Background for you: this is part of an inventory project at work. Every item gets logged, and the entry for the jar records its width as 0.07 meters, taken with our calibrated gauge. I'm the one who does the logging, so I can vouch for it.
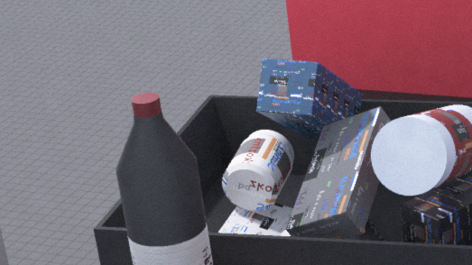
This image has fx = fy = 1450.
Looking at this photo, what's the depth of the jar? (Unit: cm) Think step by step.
Actual span = 7.0 cm (from the question)
Edge pixels: (233, 157), (284, 183)
Span in pixels = sqrt((284 - 233)**2 + (183 - 157)**2) = 57 px
Distance = focal length * actual span / span in pixels = 1450 * 7.0 / 57 = 178.1 cm
